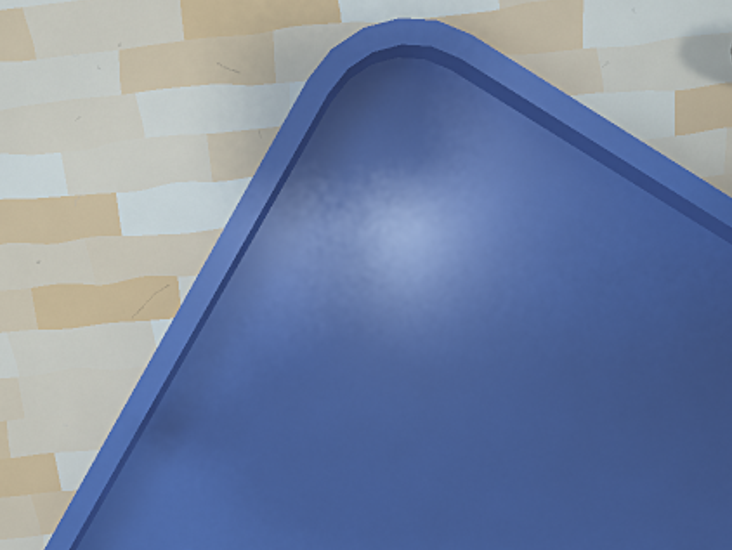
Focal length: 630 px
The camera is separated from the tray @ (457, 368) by 23 centimeters.
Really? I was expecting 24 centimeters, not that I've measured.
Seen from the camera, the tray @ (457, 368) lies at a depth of 23 centimeters.
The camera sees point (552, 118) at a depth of 20 centimeters.
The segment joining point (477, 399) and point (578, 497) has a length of 5 centimeters.
